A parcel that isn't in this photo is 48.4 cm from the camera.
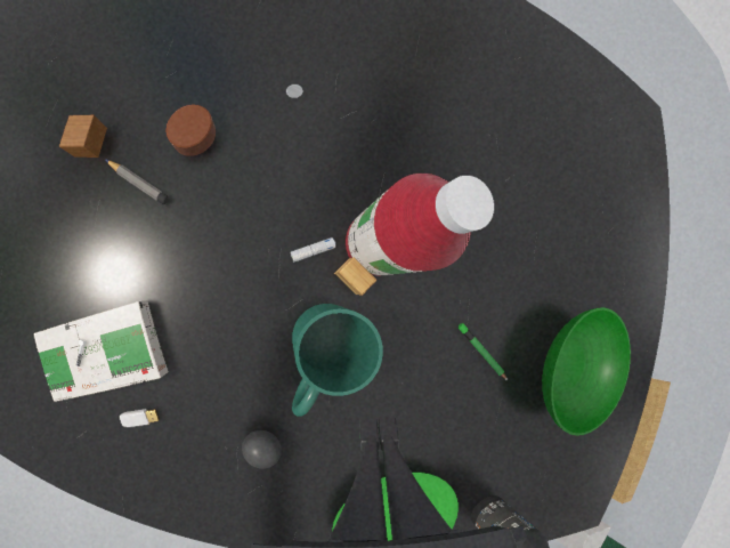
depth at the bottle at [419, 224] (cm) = 20.2
